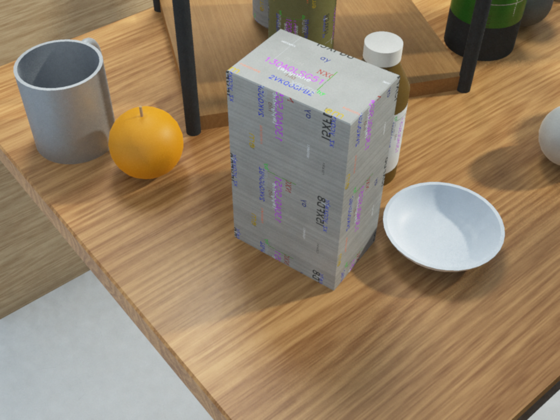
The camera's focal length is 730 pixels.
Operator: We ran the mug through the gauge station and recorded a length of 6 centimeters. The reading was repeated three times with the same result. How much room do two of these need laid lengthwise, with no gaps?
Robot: 12 centimeters.
